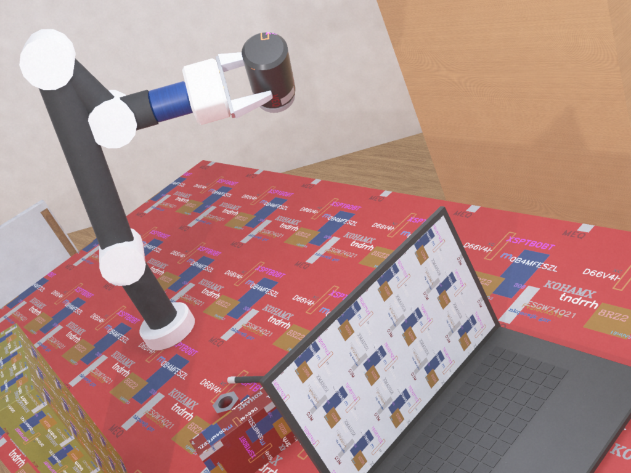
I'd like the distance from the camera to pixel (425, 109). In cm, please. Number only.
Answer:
242.5
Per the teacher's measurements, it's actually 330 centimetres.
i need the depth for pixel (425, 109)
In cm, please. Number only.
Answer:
330
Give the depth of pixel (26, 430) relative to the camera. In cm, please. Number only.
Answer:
116.5
